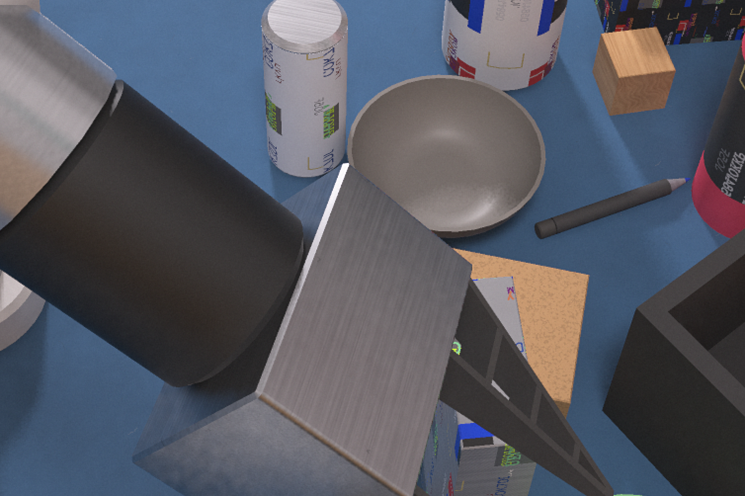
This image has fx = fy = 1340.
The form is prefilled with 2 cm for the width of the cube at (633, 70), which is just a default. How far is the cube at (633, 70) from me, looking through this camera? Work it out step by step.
Actual size ≈ 6.1 cm
Edges: (593, 76), (673, 65)
Apparent size = √((673 - 593)² + (76 - 65)²) = 81 px
Depth = focal length · actual size / apparent size = 1340 · 6.1 / 81 = 100.9 cm
